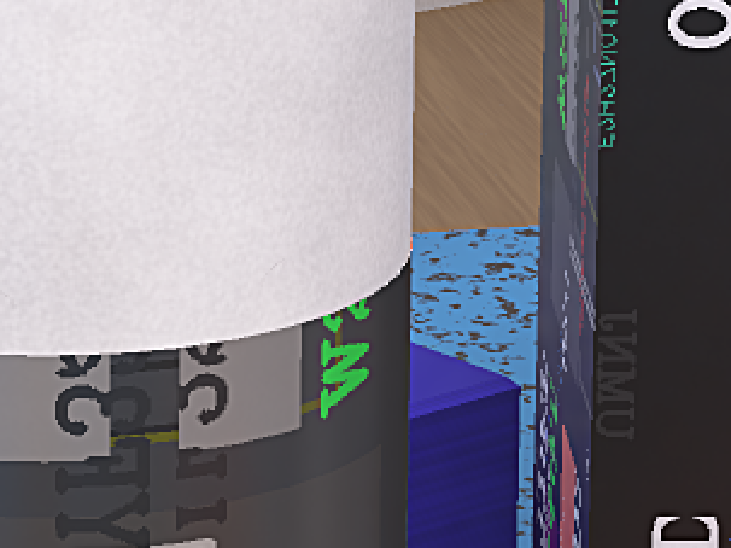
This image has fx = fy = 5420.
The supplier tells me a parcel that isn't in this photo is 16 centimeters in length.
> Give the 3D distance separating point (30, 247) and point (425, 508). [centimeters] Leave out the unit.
22.8
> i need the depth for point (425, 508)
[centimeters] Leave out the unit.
74.8
